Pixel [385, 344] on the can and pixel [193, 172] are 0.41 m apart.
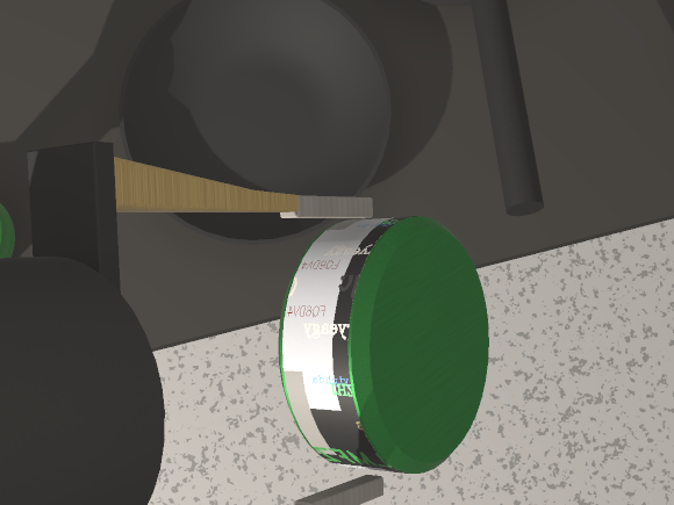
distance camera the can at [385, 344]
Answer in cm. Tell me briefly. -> Depth: 30.9cm.
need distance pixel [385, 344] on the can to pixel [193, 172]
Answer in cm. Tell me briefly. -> 41cm
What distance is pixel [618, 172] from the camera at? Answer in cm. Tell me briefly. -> 70cm.
